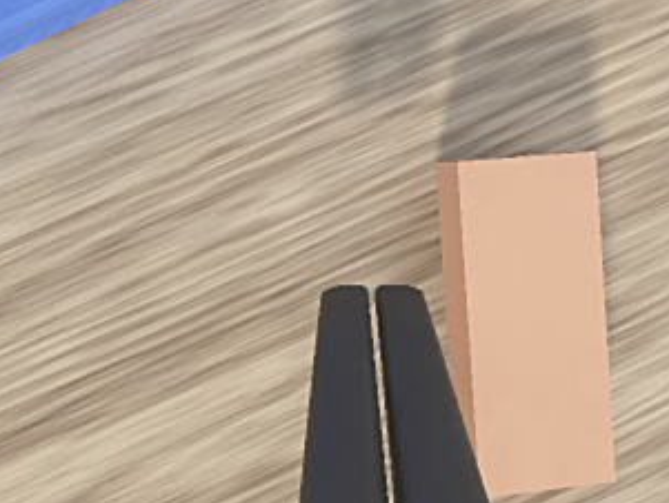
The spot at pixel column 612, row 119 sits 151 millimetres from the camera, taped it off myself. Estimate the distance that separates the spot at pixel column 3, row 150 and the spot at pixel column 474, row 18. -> The straight-line distance between the spot at pixel column 3, row 150 and the spot at pixel column 474, row 18 is 59 millimetres.
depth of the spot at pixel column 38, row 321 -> The spot at pixel column 38, row 321 is at a depth of 141 millimetres.
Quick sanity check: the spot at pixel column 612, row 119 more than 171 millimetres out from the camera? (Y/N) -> N.
